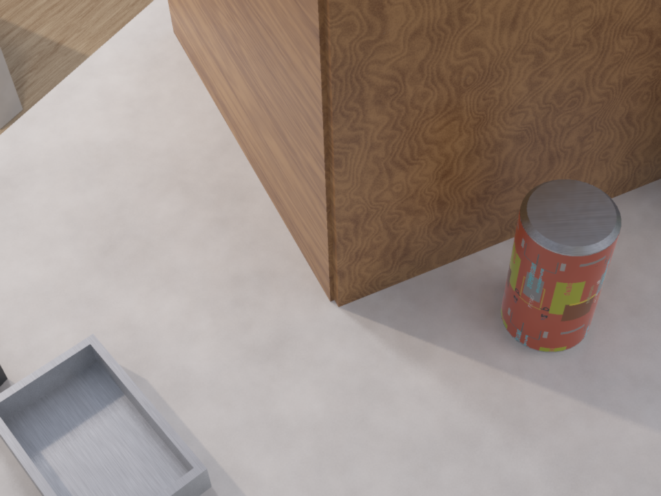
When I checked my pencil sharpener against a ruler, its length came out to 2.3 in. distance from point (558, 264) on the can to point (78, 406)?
Looks like 13.7 in.
